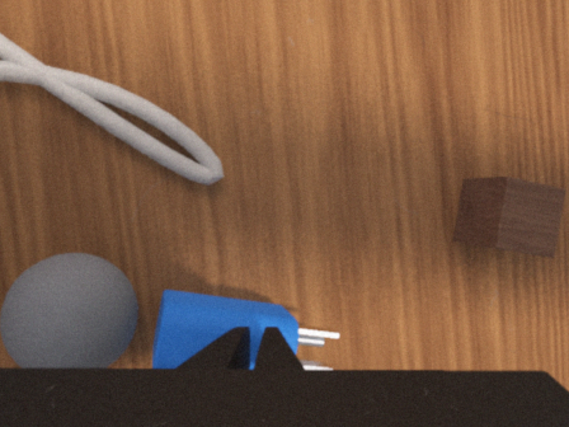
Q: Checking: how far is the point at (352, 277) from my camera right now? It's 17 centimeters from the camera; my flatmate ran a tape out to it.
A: The depth is 17 centimeters.
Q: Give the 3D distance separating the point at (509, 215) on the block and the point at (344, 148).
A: I get 6.1 centimeters.
